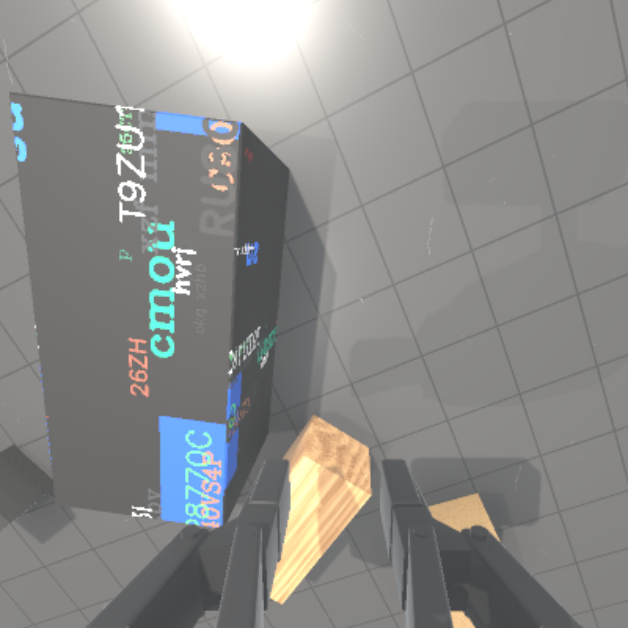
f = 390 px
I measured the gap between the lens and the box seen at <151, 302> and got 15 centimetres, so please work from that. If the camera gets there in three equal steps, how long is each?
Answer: It works out to 5 centimetres.
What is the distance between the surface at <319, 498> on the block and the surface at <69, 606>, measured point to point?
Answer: It comes to 26 centimetres.
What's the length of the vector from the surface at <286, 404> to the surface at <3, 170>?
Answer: Straight line: 21 centimetres.
